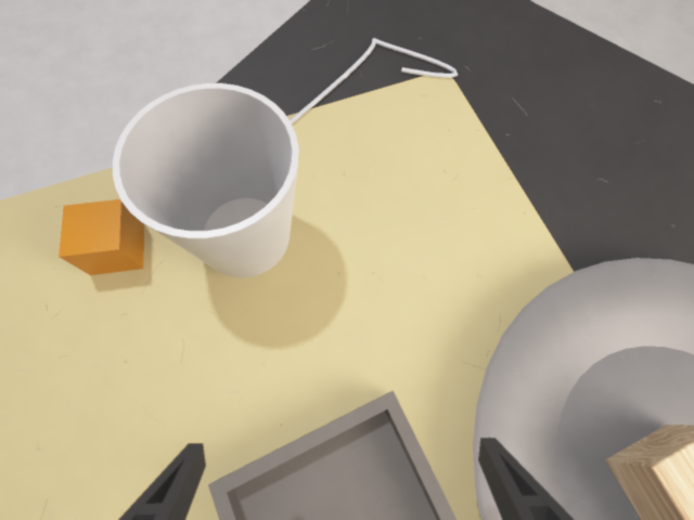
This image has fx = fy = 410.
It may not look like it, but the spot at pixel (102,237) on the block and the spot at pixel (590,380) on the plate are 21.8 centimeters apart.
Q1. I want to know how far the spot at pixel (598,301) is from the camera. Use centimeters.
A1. 18.6 centimeters

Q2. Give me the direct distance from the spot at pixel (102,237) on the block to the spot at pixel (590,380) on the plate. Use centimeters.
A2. 21.8 centimeters

